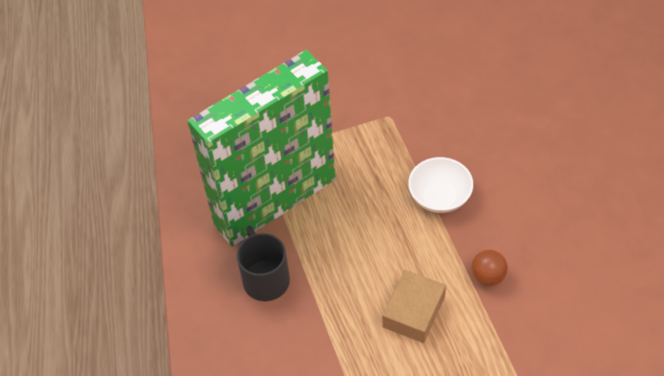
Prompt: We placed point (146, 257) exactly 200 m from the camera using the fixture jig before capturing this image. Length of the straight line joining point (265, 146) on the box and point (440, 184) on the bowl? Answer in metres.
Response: About 0.34 m

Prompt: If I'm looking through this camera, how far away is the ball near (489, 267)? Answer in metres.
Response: About 1.63 m

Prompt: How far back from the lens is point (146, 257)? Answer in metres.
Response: Roughly 2.61 m. The 200 m figure must have the wrong number or unit.

